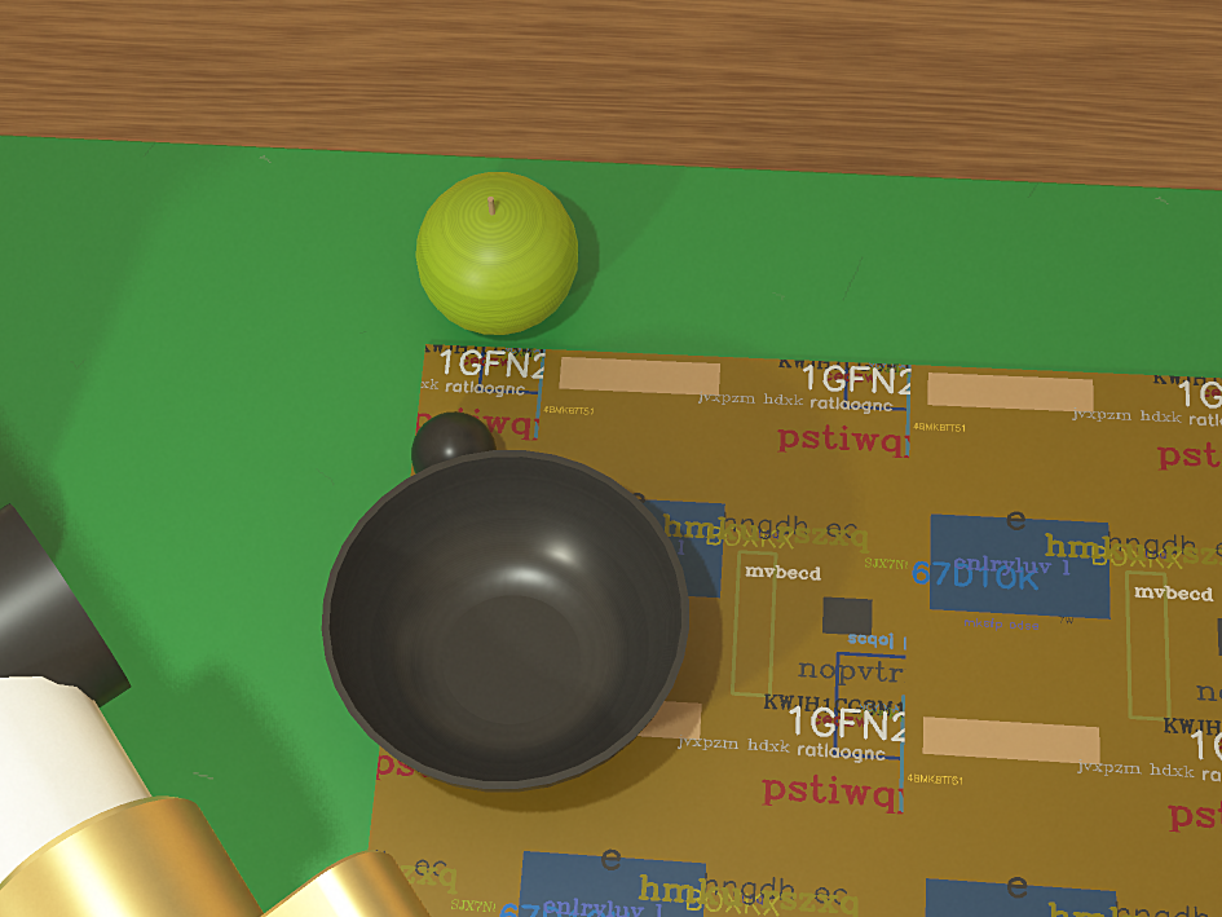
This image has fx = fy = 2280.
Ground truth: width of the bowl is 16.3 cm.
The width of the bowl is 16.3 cm.
